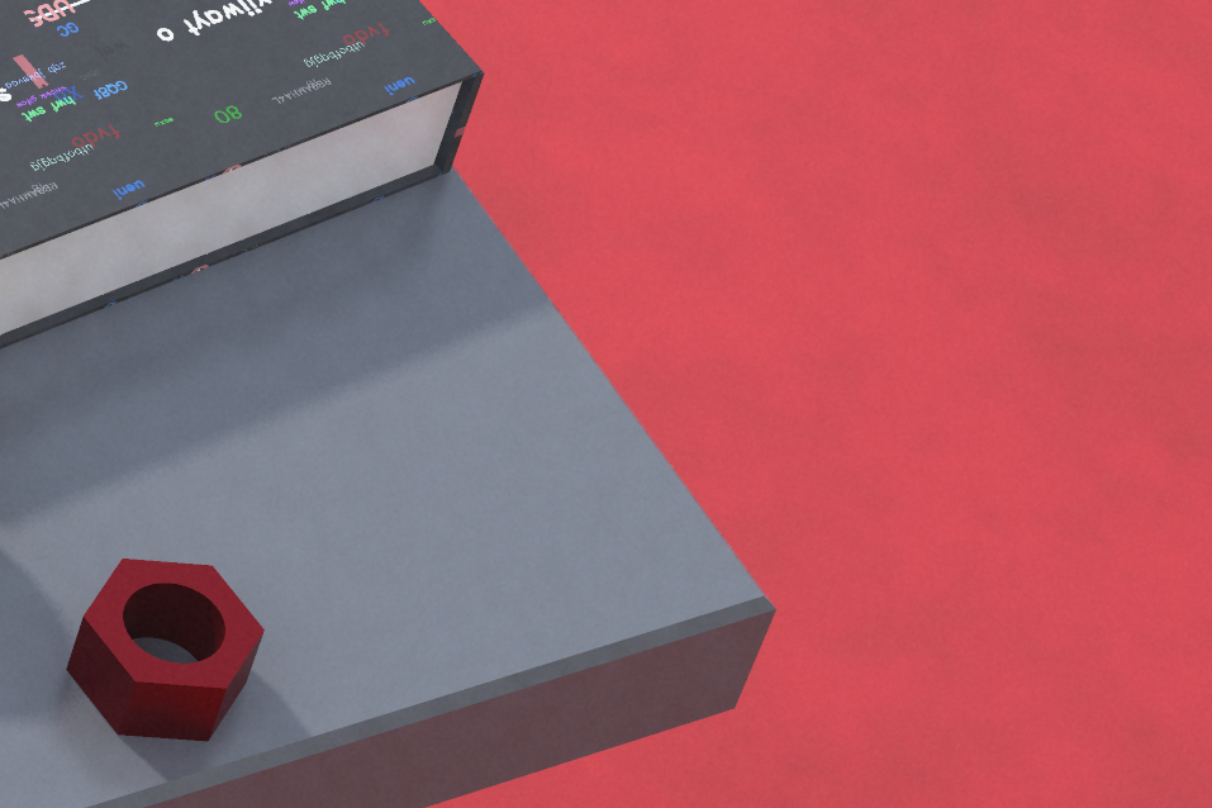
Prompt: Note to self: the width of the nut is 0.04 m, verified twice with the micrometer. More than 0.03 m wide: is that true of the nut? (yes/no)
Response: Yes.

